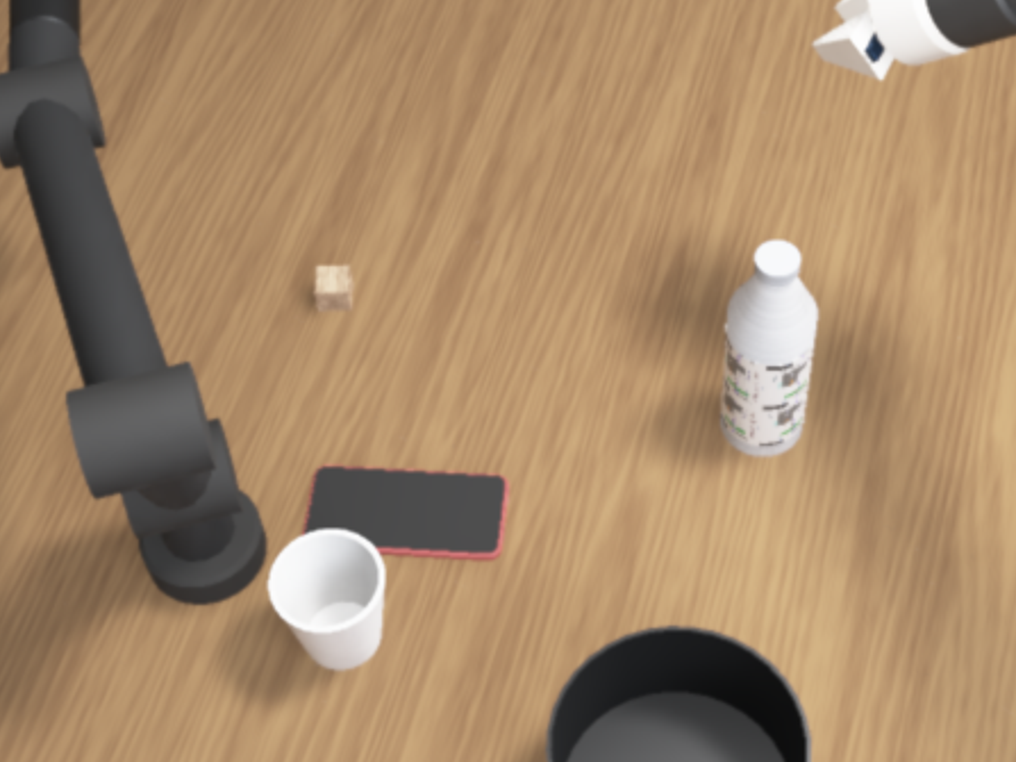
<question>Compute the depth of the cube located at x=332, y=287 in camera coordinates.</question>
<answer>149 centimetres.</answer>
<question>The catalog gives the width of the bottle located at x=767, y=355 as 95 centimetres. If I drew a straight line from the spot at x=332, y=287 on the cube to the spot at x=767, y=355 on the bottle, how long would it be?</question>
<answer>38 centimetres.</answer>
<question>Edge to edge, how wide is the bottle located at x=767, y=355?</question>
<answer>That 95 centimetres doesn't fit this picture. I'd estimate 6 centimetres.</answer>
